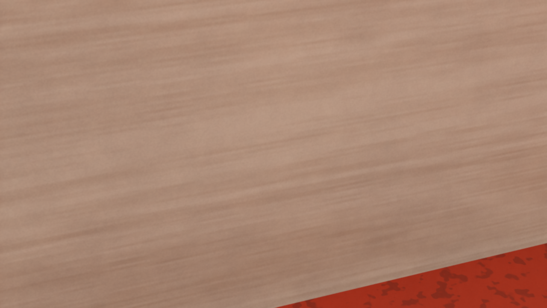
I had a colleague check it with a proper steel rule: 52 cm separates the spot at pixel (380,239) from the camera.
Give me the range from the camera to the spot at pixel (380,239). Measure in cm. 52 cm.
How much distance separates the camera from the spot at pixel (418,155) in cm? About 50.1 cm.
